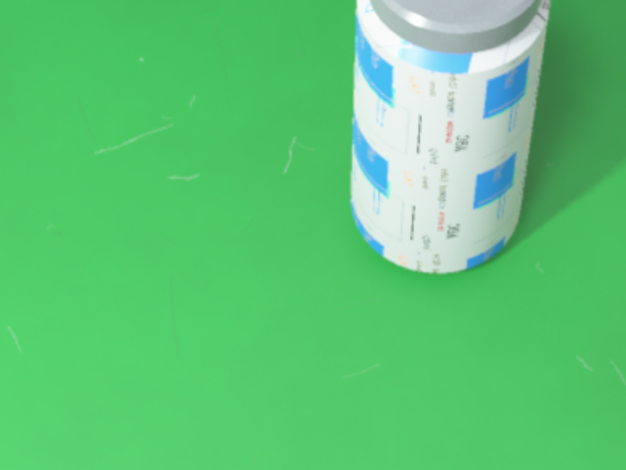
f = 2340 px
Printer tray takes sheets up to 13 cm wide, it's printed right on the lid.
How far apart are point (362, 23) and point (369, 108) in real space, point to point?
Just about 4 cm.
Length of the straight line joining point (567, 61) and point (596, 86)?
My estimate is 1.5 cm.
